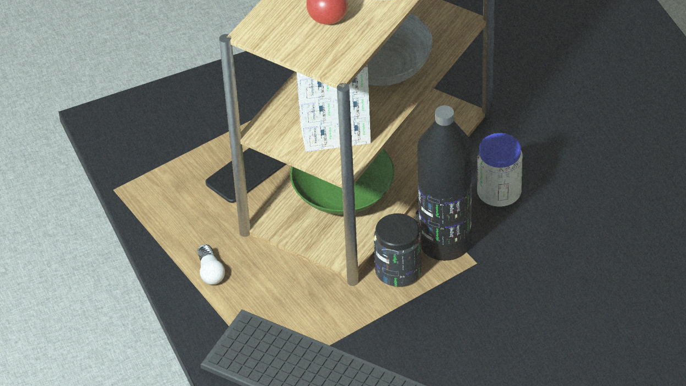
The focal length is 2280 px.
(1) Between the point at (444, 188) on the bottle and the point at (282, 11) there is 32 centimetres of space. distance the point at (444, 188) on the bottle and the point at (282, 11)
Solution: 32 centimetres
